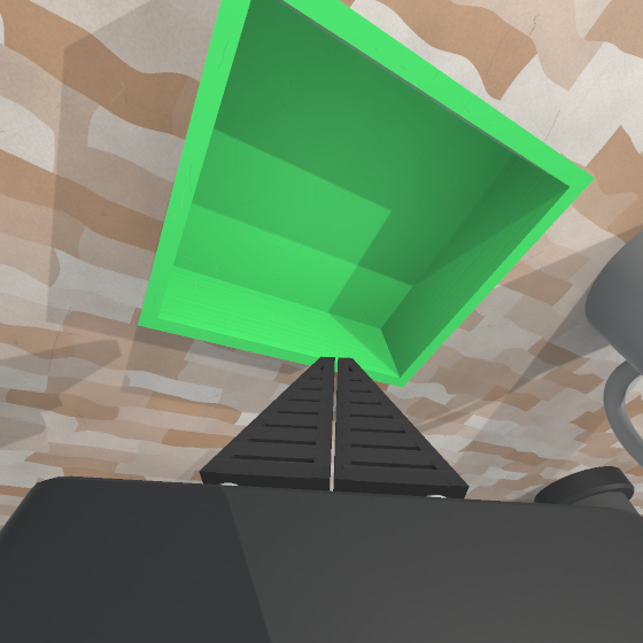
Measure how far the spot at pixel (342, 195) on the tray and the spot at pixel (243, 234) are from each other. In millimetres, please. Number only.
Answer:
41
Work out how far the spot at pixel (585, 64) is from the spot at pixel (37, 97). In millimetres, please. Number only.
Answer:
174
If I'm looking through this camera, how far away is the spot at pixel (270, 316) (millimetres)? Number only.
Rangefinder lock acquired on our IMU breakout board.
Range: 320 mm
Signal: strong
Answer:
153
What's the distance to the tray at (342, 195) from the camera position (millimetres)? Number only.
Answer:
139
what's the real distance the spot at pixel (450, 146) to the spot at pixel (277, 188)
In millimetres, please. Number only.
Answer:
64
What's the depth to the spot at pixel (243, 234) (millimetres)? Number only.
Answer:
143
